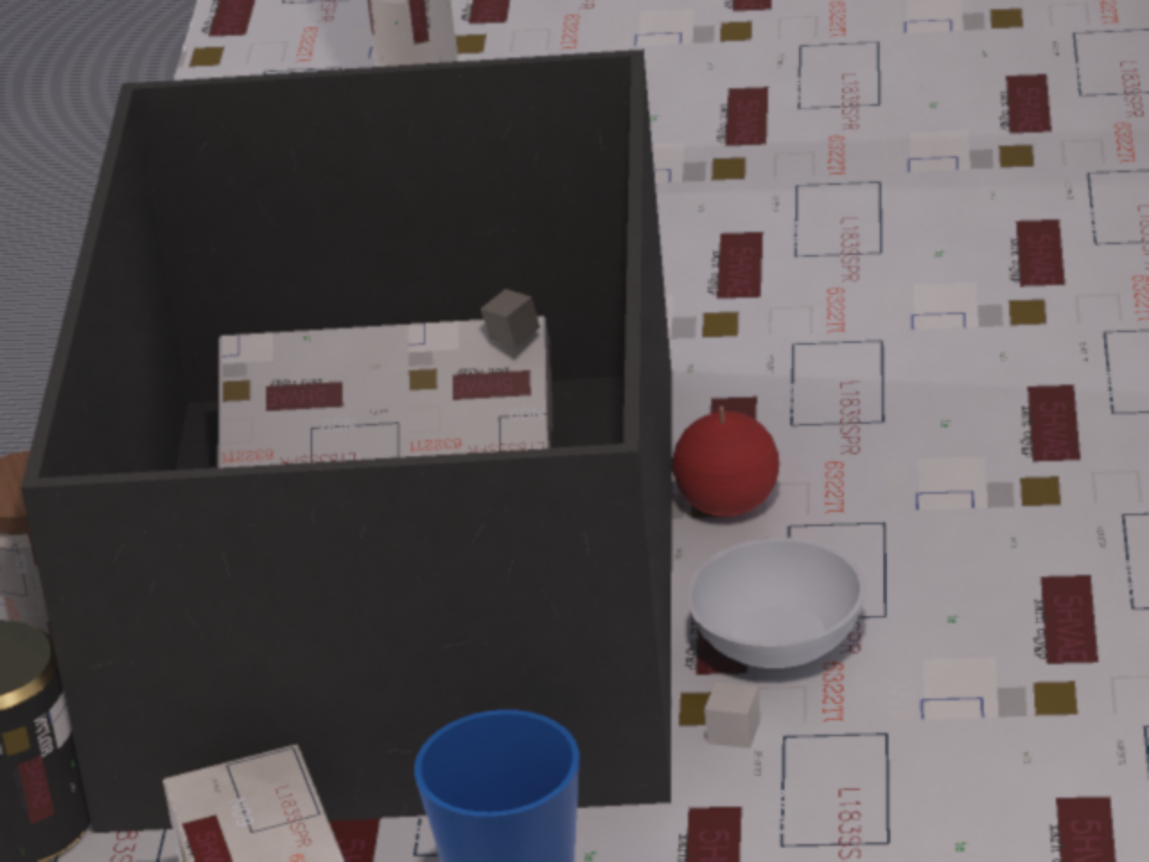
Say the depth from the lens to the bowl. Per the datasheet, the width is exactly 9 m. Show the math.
9 m can't be right, so I'll go by the picture.
Real size ≈ 9.3 cm
Edges: (688, 602), (862, 602)
Size in pixels = 862 - 688 = 174 px
Focal length ≈ 3720 px
Depth = focal length * real size / size in pixels = 3720 * 9.3 / 174 = 198.8 cm
